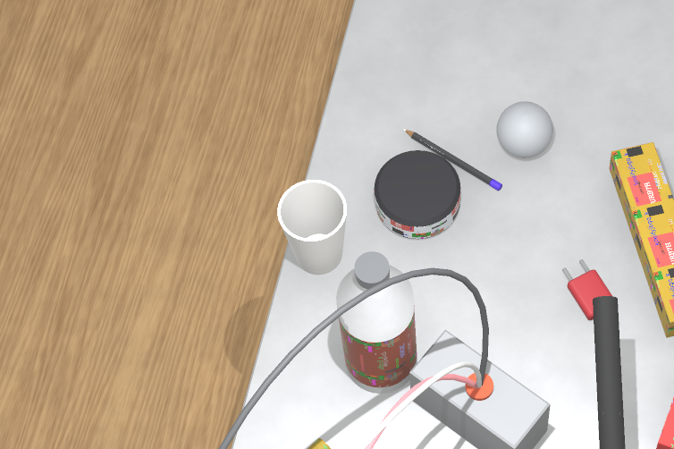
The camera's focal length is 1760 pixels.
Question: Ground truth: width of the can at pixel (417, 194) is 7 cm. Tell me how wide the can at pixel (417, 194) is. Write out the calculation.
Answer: True size = 7.0 cm (given)
Answer: 7.0 cm
